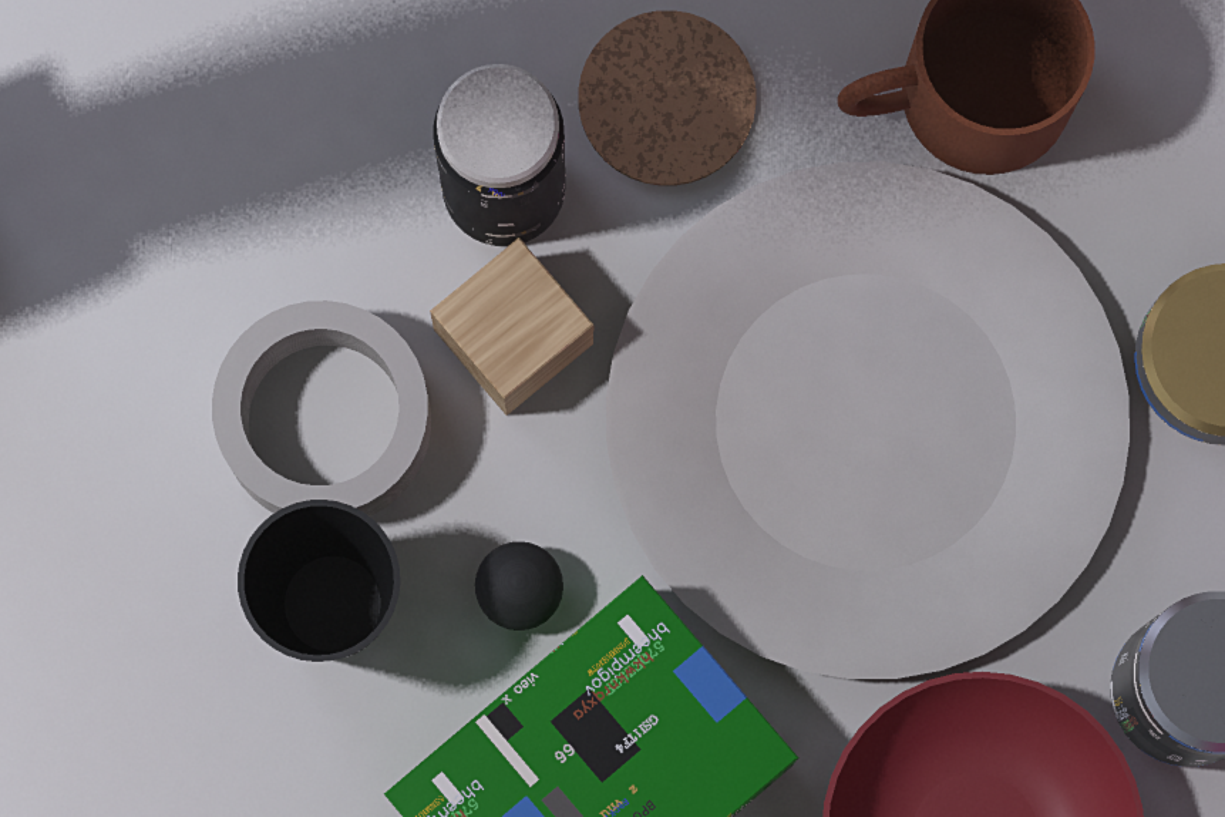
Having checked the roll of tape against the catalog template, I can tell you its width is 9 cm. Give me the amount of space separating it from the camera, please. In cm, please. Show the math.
Physical size = 9.0 cm (from the question)
Edges: (212, 404), (430, 410)
Size in pixels = √((430 - 212)² + (410 - 404)²) = 218 px
Focal length ≈ 4070 px
Depth = focal length × physical size / size in pixels = 4070 × 9.0 / 218 = 168.0 cm
